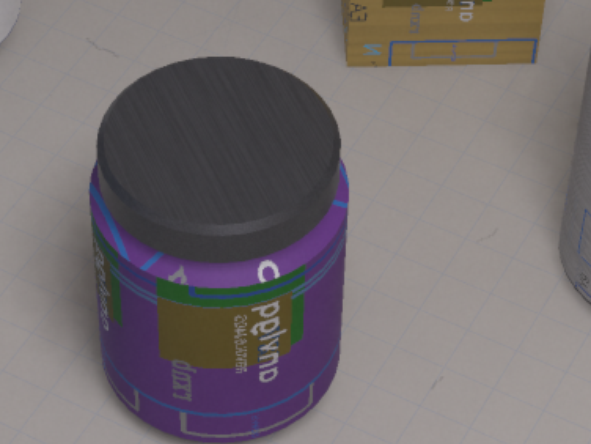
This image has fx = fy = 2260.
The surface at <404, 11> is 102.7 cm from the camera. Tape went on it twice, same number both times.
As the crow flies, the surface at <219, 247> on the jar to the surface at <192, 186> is 2.5 cm.
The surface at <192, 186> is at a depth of 82.4 cm.
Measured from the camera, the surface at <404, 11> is 102.7 cm away.
